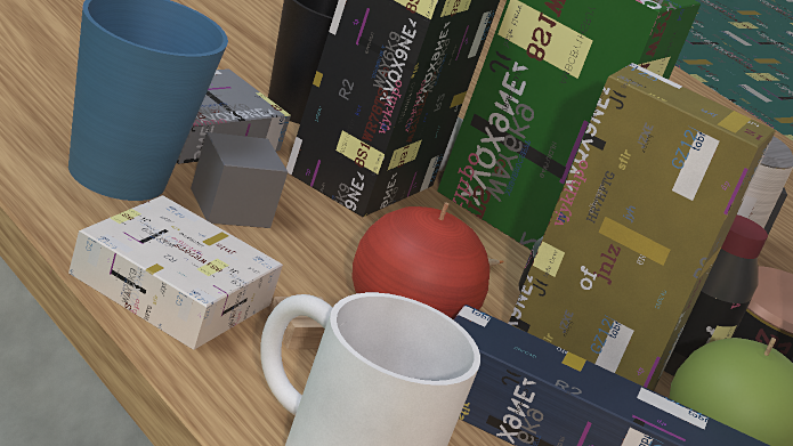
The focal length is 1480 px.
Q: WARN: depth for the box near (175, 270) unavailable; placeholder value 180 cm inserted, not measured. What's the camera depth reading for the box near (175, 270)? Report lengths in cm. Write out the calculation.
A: Real size ≈ 9.6 cm
Opposite edges: (94, 224), (252, 315)
Size in the image = √((252 - 94)² + (315 - 224)²) = 182 px
Distance from the camera = focal length · real size / size in the image = 1480 · 9.6 / 182 = 78.1 cm
